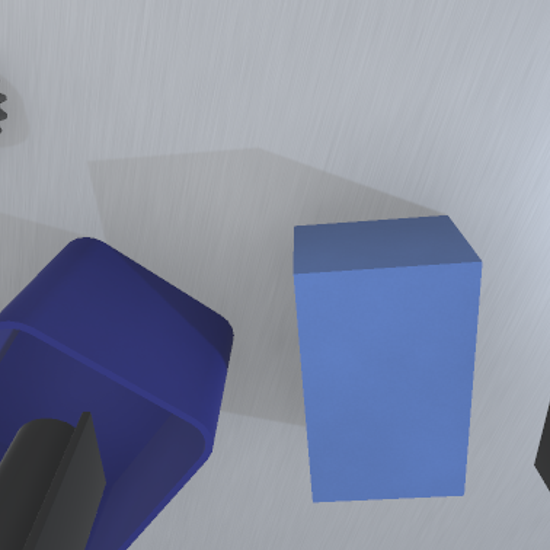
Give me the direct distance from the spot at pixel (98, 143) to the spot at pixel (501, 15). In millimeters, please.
123 mm or so.

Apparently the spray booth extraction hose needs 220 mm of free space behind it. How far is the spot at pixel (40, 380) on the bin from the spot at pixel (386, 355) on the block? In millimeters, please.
131 mm

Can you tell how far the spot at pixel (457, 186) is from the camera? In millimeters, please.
About 172 mm.

